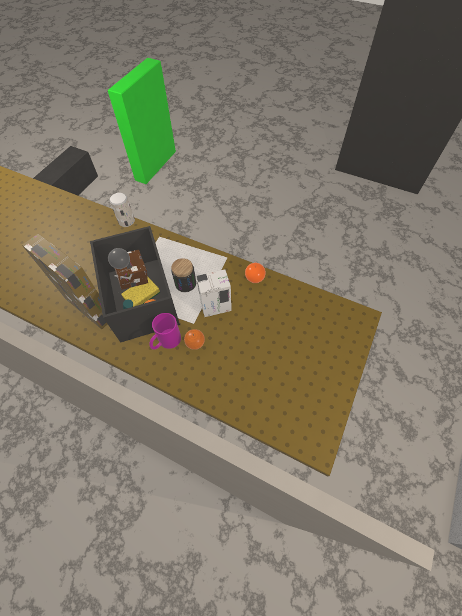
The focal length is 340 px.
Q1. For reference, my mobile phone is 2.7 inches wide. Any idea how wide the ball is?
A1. 2.5 inches.

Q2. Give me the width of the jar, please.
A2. 2.8 inches.

